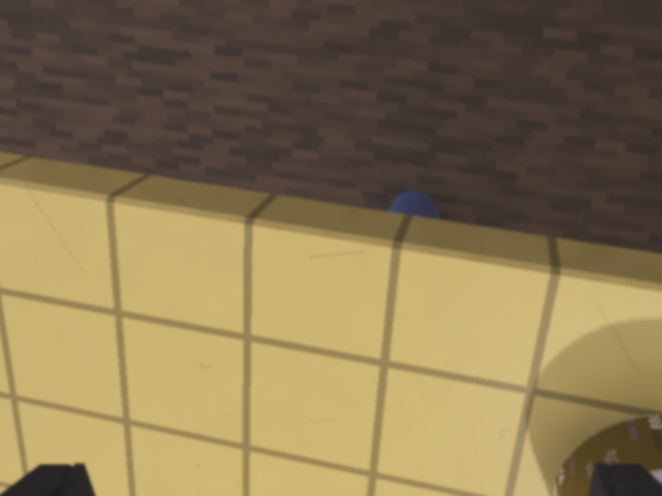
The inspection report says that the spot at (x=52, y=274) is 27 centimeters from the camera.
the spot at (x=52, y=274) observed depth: 27 centimeters
